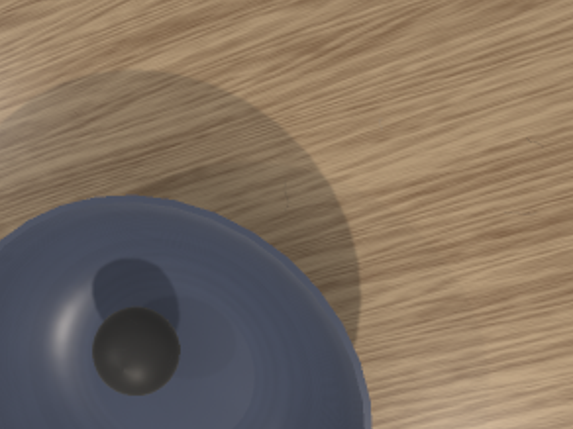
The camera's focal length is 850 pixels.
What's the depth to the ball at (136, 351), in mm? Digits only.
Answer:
359
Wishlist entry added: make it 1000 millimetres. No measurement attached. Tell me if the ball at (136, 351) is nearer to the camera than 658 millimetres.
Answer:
yes
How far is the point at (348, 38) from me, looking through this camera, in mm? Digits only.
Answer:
355
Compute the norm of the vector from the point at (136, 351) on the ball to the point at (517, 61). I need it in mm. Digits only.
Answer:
194
